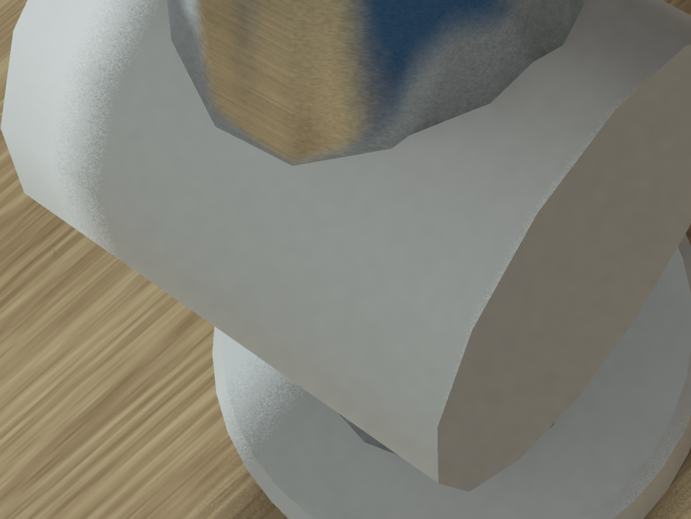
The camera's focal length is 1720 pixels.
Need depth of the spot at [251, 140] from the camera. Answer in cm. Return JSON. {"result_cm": 32.8}
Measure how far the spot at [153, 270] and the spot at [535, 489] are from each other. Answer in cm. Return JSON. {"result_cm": 14.7}
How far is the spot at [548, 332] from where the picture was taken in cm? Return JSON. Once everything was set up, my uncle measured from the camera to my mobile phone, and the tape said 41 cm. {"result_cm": 35.1}
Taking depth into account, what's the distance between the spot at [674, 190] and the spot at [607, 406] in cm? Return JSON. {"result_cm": 11.3}
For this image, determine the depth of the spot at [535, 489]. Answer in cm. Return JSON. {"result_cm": 46.5}
